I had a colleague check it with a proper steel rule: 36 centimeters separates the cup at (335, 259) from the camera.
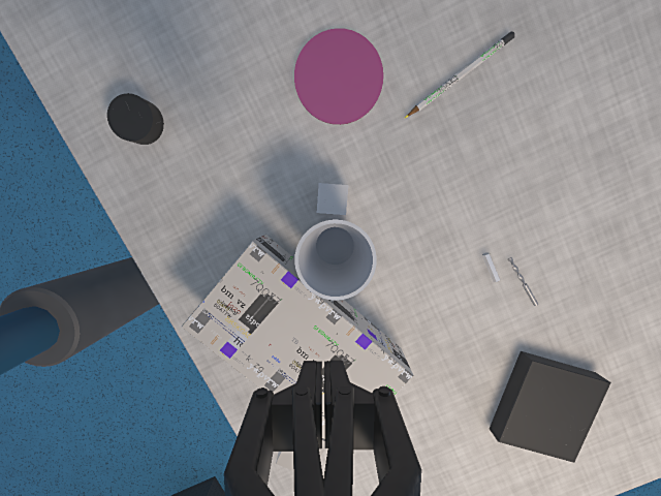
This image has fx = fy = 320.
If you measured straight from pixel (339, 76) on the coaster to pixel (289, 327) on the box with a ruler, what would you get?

25.7 centimeters

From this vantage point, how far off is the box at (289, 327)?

31.1 centimeters

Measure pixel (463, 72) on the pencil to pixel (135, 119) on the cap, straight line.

33.3 centimeters

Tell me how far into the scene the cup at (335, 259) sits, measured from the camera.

36 centimeters

